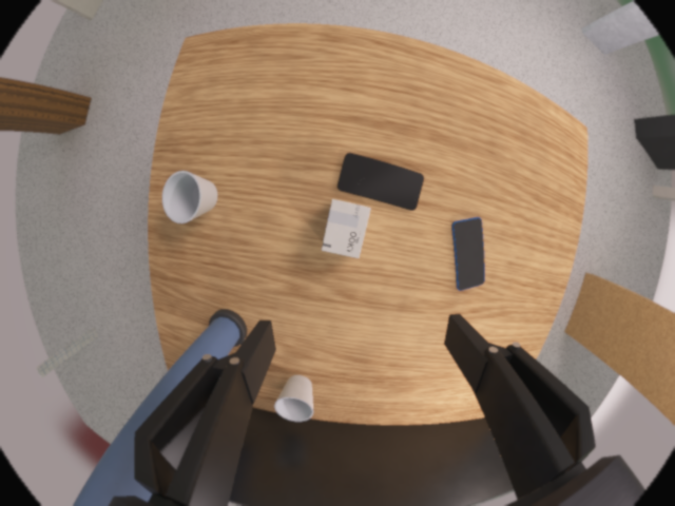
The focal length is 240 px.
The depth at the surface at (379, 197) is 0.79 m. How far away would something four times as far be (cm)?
316 cm
